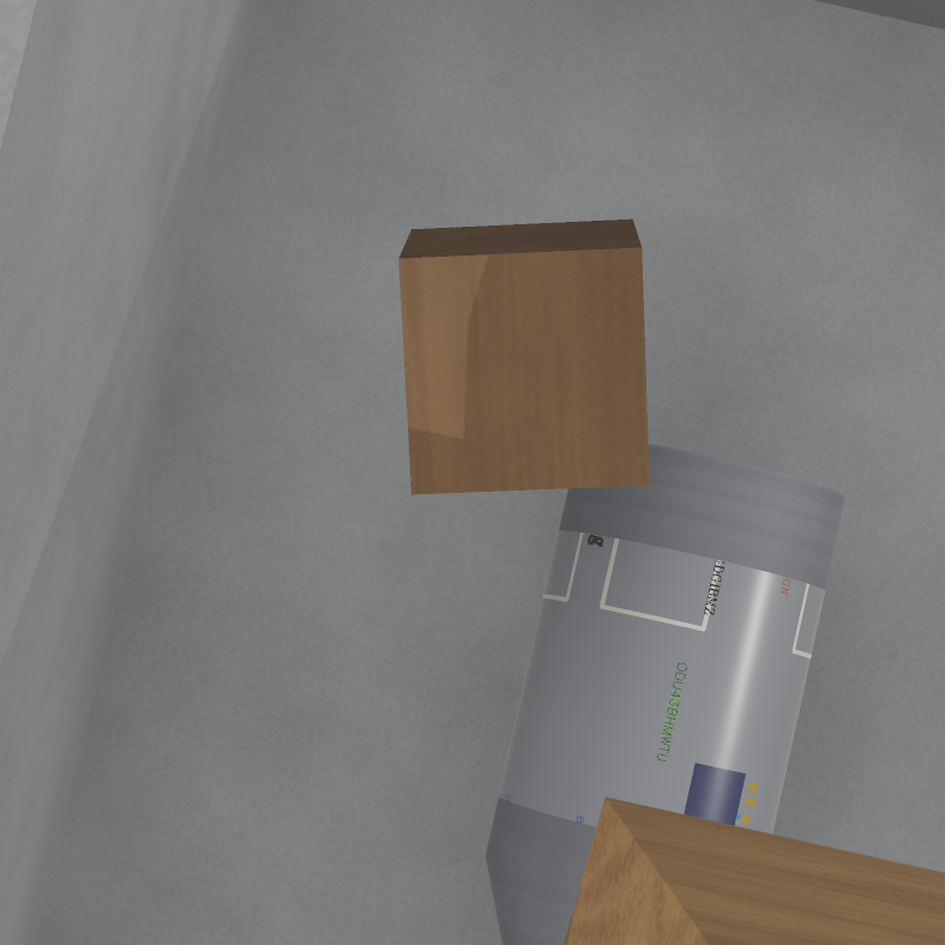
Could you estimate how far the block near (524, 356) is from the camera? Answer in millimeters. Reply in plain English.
Looks like 329 millimeters.

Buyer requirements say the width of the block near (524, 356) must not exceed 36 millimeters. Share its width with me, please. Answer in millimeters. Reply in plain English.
33 millimeters wide.

